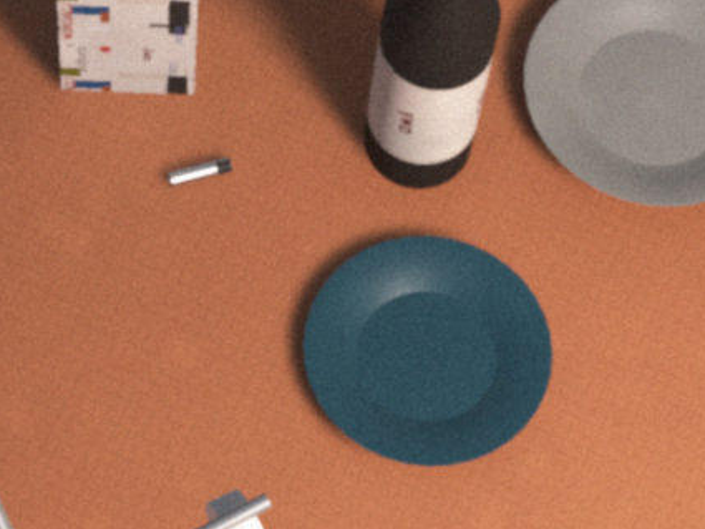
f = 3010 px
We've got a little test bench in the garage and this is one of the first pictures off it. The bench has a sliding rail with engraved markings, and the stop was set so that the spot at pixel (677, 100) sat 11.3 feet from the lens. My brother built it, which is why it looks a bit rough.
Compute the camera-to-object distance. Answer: In camera coordinates, the spot at pixel (677, 100) has a depth of 11.3 feet.
